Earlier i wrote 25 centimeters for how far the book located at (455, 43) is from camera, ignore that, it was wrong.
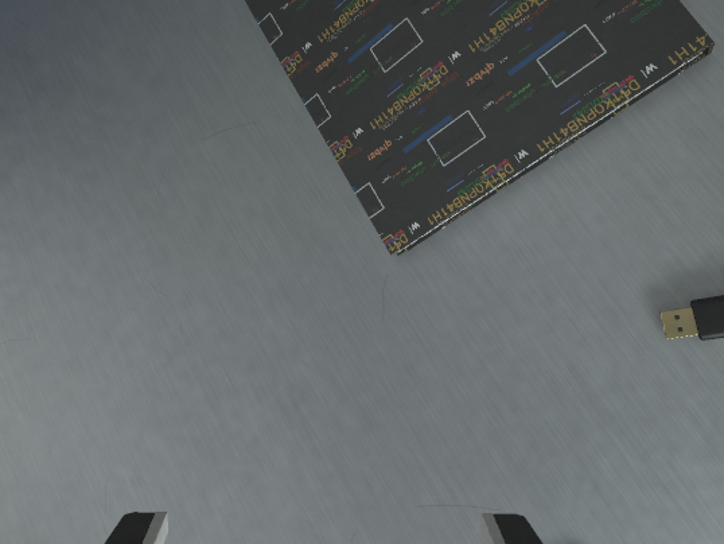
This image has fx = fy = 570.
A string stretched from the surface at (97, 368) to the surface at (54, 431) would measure 7 centimeters.
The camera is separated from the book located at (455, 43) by 29 centimeters.
